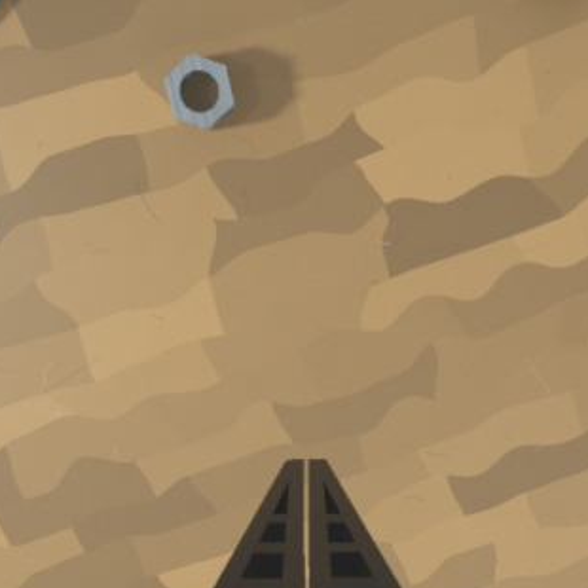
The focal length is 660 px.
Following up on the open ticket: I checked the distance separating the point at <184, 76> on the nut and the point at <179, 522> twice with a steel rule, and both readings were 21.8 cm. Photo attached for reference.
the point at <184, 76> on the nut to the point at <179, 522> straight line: 21.8 cm
